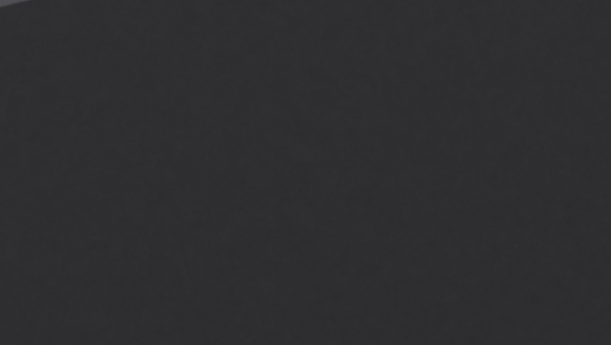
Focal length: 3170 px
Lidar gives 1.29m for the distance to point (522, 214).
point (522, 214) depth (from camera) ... 1.29m
